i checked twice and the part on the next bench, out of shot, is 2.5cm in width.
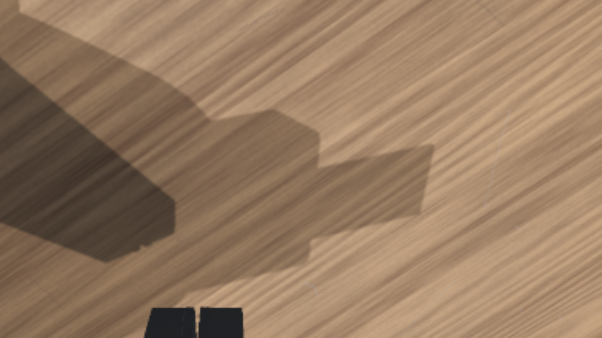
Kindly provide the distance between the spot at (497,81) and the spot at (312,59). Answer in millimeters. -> 40 millimeters.
